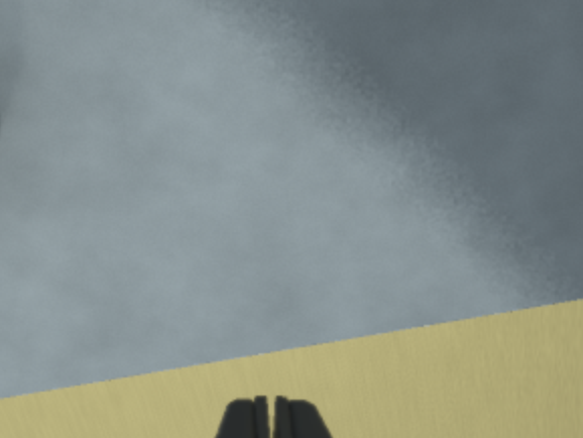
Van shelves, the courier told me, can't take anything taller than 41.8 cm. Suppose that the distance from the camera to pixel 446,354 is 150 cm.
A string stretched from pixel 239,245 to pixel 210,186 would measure 3.4 cm.
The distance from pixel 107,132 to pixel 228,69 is 6.2 cm.
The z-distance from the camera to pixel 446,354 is 150 cm.
